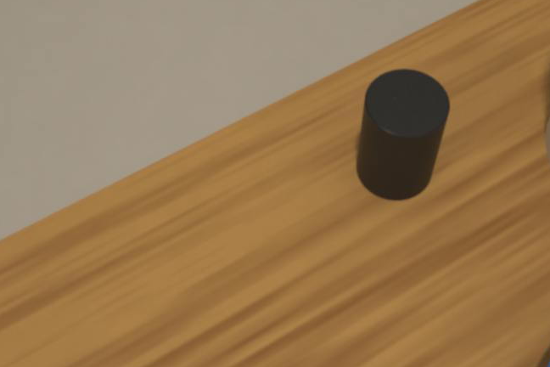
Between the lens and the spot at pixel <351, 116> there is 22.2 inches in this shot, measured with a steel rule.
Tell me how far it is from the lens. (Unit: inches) It's 22.2 inches.
